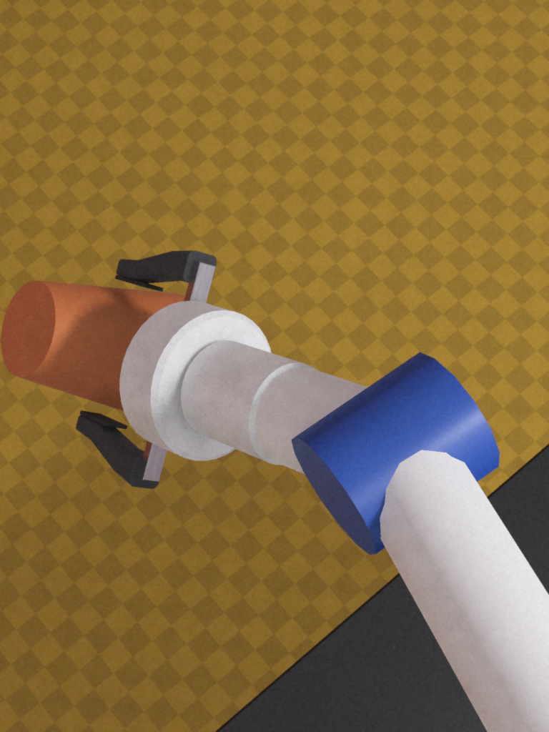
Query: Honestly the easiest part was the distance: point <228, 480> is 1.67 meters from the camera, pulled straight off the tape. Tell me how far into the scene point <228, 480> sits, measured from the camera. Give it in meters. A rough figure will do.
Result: No need to estimate: it's 1.67 meters.
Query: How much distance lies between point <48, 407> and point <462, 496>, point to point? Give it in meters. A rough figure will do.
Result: Straight line: 1.3 meters.
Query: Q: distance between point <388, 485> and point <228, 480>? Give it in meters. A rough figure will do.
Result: Straight line: 1.21 meters.
